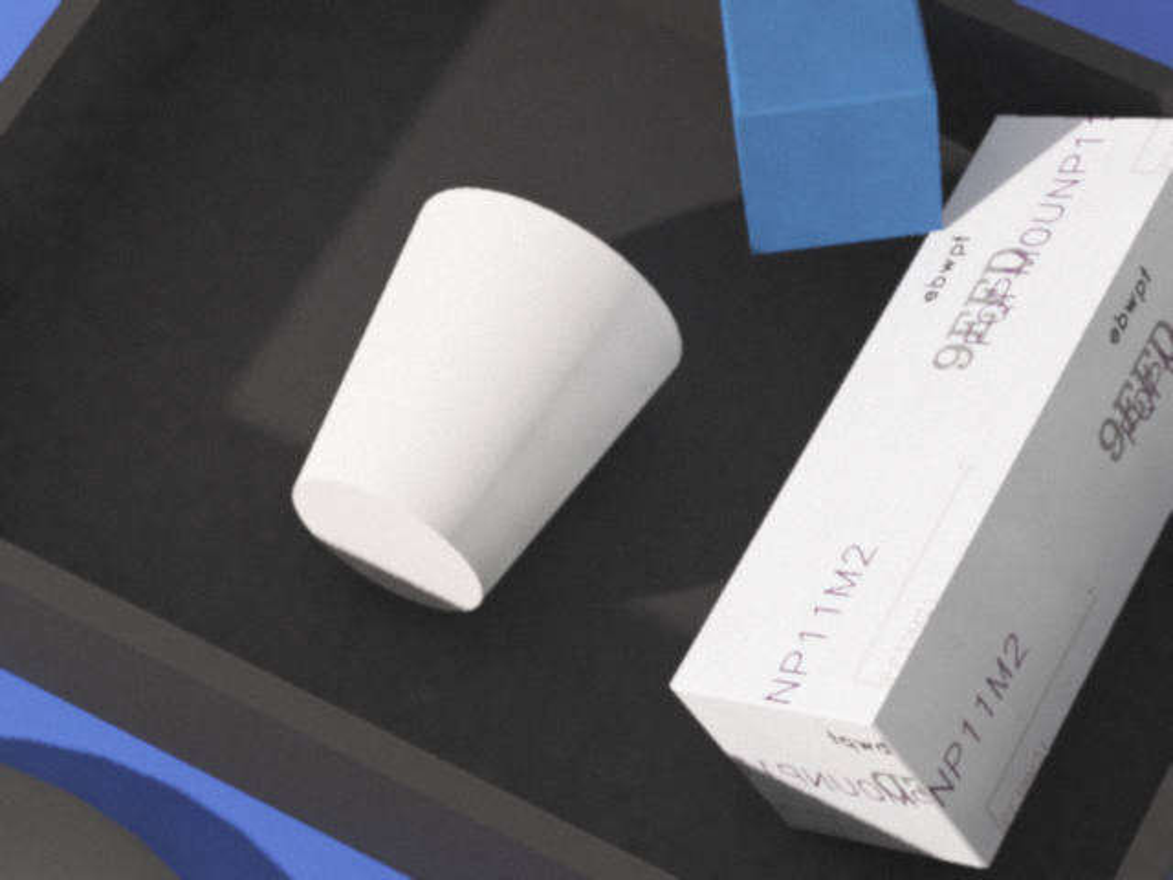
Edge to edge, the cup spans 74 millimeters.
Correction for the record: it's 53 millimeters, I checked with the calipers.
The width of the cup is 53 millimeters.
